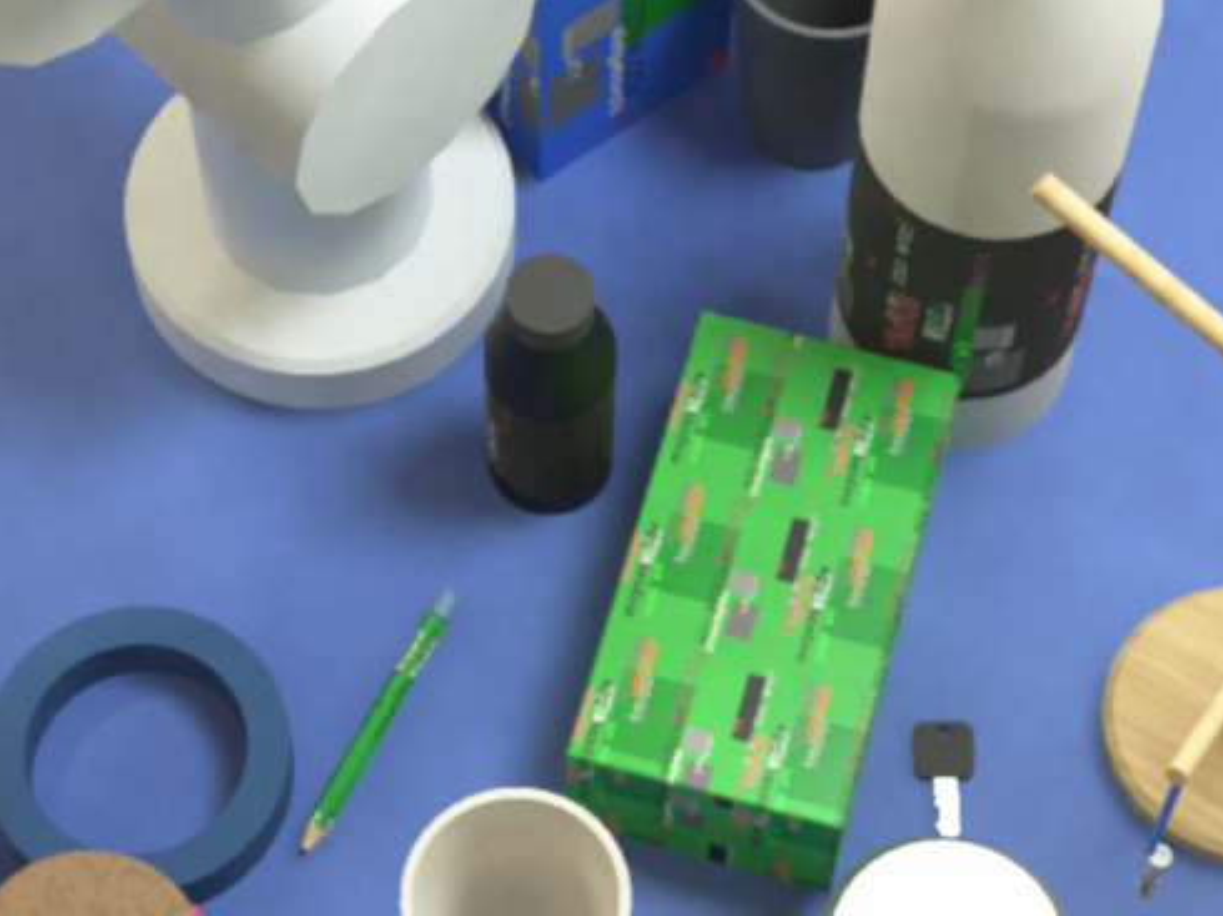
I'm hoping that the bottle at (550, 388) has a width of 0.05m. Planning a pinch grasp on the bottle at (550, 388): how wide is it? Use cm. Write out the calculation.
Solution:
Distance from the camera ≈ 126.0 cm
Endpoints: (485, 384), (615, 384)
Size in pixels = 615 − 485 = 130 px
Focal length ≈ 3740 px
Physical size = distance from the camera × size in pixels ÷ focal length = 126.0 × 130 ÷ 3740 = 4.4 cm
